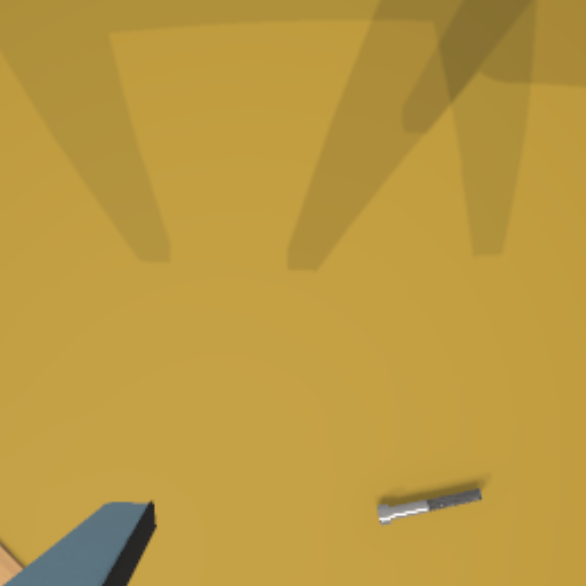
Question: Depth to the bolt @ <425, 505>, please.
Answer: 17.2 centimeters

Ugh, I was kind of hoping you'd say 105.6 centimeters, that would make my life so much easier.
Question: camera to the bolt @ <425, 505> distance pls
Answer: 17.2 centimeters

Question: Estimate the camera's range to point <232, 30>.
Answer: 16.1 centimeters

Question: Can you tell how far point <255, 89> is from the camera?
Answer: 16.3 centimeters

